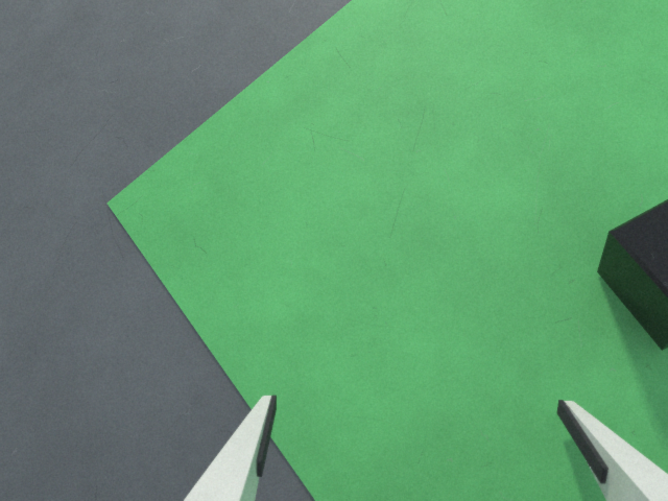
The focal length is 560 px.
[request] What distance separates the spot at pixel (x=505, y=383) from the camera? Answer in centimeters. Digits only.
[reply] 17.6
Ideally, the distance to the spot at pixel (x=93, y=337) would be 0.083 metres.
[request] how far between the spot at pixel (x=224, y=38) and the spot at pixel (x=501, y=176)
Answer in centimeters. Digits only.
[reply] 16.8
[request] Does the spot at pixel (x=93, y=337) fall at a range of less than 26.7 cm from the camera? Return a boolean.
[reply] true
